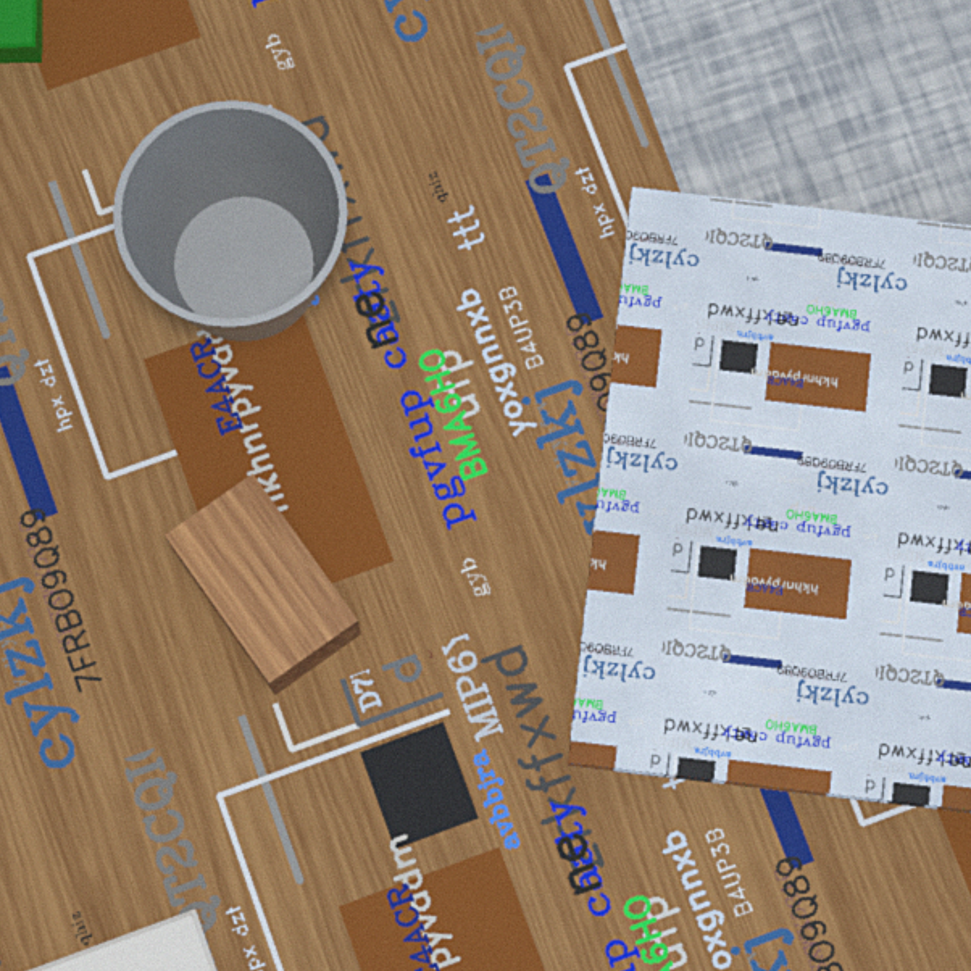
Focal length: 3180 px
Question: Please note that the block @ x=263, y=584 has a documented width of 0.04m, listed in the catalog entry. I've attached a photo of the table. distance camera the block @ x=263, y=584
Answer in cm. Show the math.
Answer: Physical span = 4.0 cm (given)
Edge pixels: (220, 614), (308, 552)
Apparent span = √((308 - 220)² + (614 - 552)²) = 108 px
Depth = focal length · physical span / apparent span = 3180 · 4.0 / 108 = 117.8 cm
